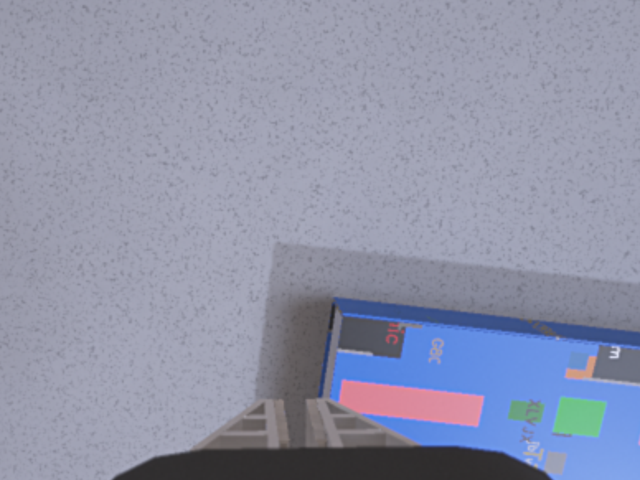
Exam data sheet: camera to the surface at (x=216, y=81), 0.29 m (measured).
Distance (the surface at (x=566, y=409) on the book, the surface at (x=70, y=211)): 0.23 m.
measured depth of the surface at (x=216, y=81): 0.29 m.
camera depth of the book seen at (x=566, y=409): 0.29 m.
